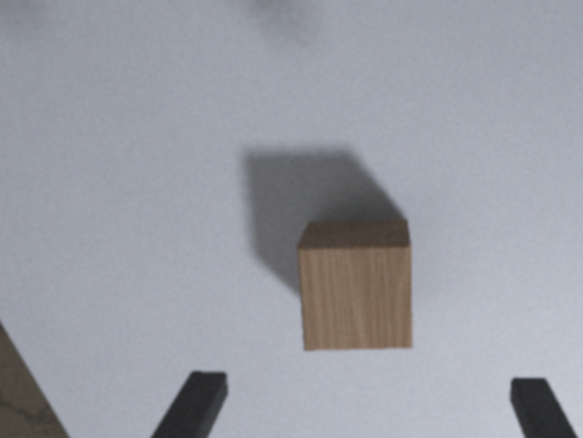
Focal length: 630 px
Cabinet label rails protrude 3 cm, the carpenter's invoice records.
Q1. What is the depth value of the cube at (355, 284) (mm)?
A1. Around 231mm

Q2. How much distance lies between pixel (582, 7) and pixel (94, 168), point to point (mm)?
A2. Around 207mm

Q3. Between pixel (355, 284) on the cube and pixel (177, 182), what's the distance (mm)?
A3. Around 92mm

